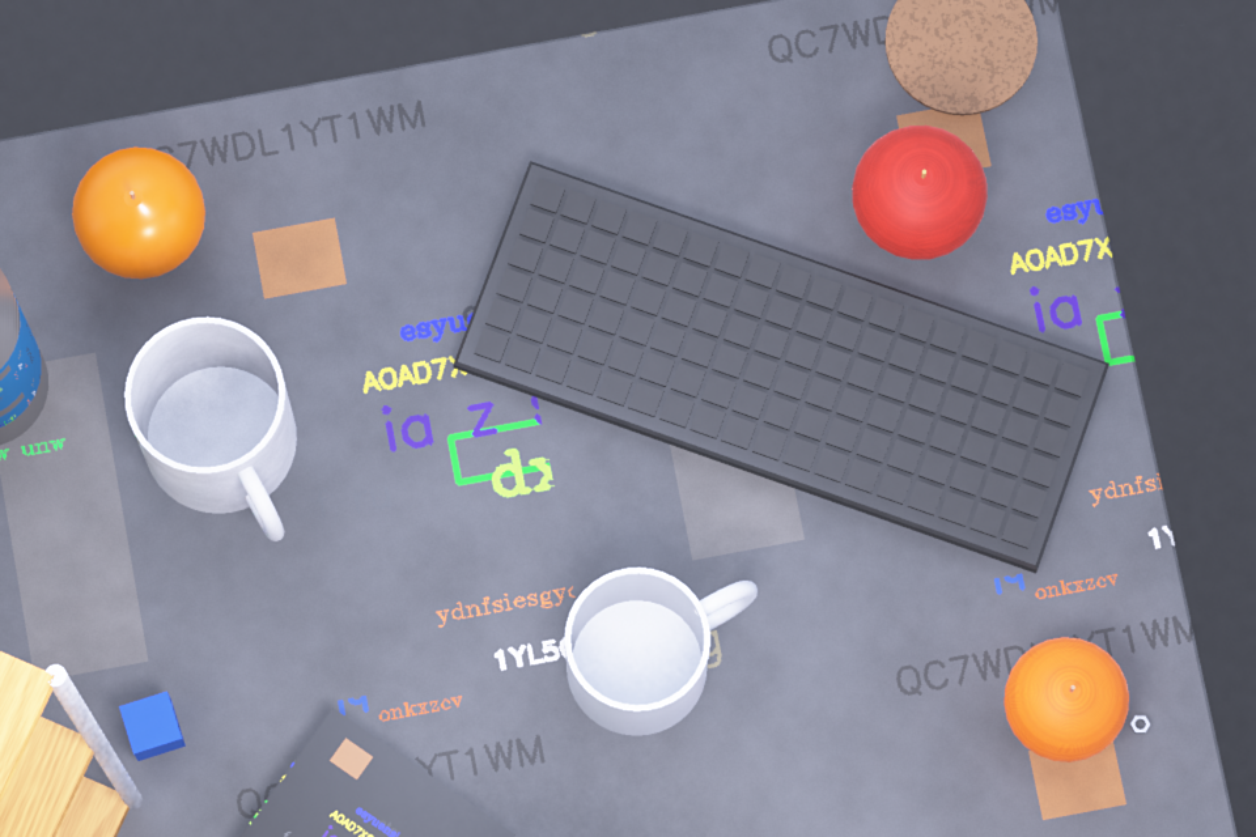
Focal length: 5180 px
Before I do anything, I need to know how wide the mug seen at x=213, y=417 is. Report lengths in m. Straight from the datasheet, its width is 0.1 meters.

0.1 meters

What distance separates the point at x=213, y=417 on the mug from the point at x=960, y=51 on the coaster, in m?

0.5 meters

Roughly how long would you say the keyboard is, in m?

0.36 meters

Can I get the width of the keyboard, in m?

0.13 meters

